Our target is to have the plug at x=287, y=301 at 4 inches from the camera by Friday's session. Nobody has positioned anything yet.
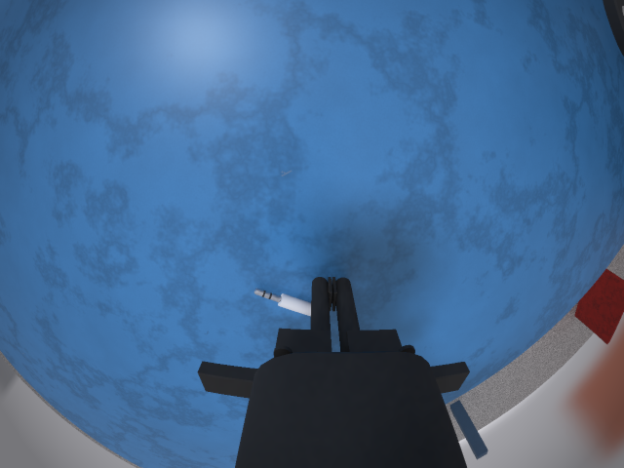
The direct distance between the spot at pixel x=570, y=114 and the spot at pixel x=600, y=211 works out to 5 inches.
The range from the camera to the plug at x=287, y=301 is 5 inches.
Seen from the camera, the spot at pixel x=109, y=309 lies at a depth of 5 inches.
